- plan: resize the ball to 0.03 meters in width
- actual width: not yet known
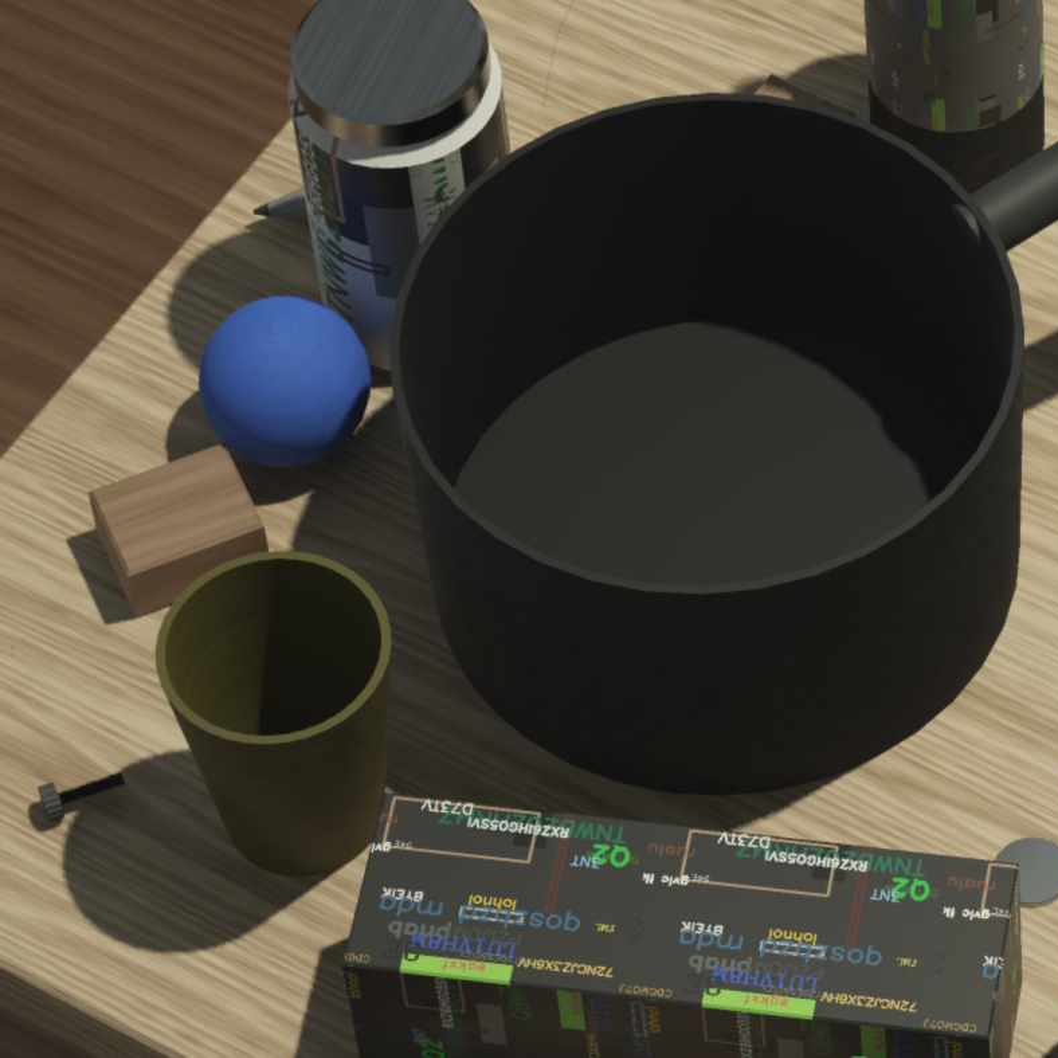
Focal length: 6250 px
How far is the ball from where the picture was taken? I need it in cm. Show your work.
Actual size ≈ 5.6 cm
Endpoints: (199, 381), (369, 381)
Apparent size = 369 − 199 = 170 px
Depth = focal length × actual size / apparent size = 6250 × 5.6 / 170 = 205.9 cm
